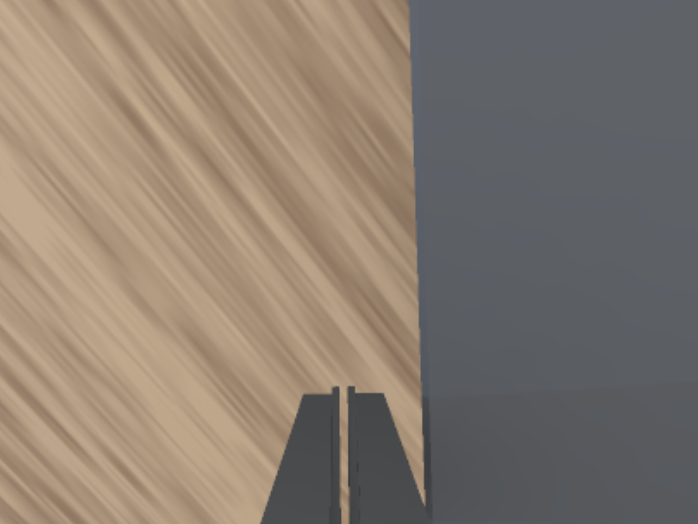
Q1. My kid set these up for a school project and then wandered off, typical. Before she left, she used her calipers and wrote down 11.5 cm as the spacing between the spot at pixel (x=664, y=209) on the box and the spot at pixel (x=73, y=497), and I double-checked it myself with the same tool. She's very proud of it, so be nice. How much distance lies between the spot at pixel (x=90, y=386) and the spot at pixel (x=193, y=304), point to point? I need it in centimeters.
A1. 2.4 cm

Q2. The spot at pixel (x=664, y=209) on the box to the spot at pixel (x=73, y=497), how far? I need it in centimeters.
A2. 11.5 cm

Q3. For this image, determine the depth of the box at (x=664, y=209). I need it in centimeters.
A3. 8.5 cm

